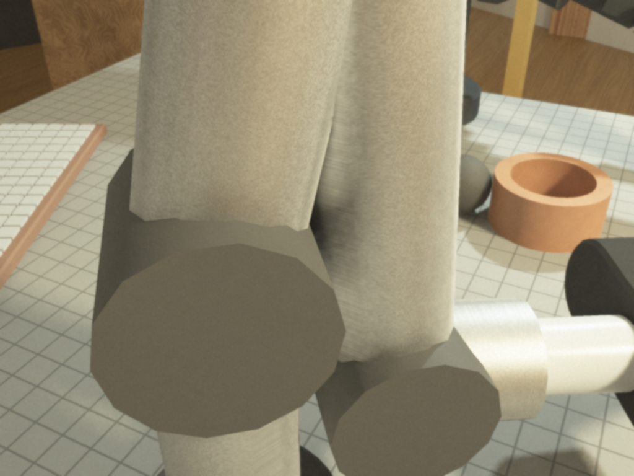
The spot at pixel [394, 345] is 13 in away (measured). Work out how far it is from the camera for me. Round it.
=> 13 in
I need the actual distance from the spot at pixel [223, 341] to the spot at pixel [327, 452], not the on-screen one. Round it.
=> 10 in
